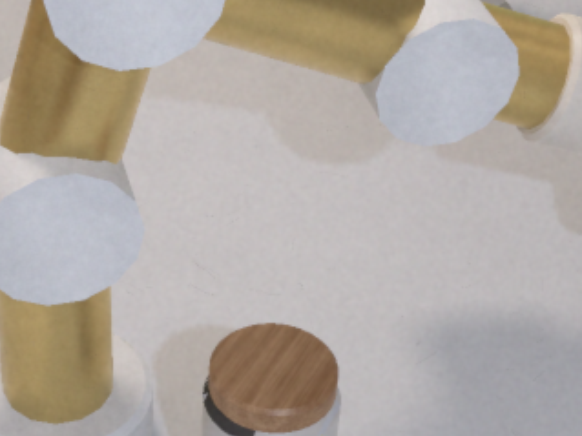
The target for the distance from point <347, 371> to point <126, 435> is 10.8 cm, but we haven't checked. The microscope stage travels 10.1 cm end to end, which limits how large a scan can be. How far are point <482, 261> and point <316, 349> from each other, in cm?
24.8
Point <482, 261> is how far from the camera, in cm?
87.9
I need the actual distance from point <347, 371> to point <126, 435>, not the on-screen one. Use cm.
14.6
